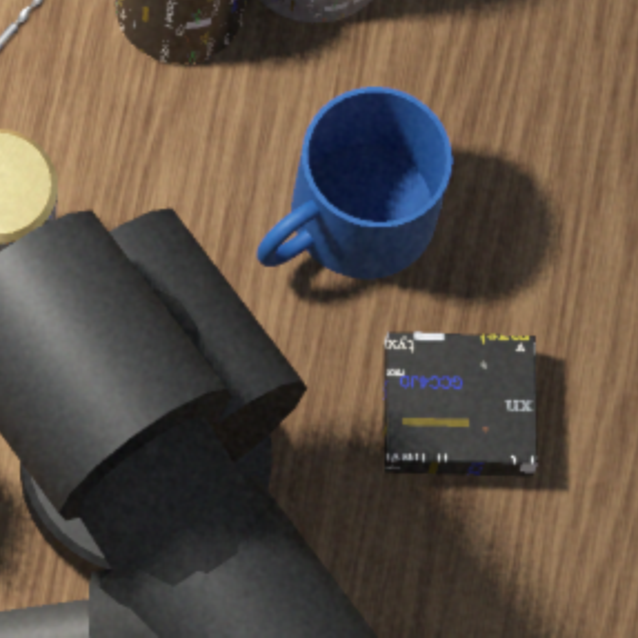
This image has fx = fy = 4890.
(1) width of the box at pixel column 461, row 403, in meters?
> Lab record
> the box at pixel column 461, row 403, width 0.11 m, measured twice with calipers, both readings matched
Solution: 0.11
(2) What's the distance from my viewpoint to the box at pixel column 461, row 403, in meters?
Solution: 3.61
